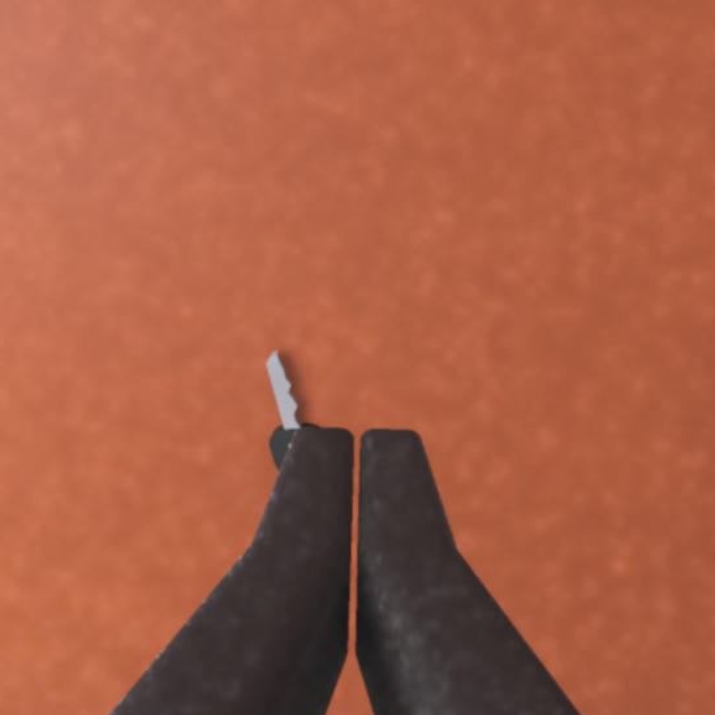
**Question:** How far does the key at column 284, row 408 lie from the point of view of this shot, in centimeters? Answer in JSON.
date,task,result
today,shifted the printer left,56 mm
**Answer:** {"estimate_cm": 17.6}

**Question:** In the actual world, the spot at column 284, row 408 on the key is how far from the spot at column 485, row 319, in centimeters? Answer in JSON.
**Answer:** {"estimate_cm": 7.1}

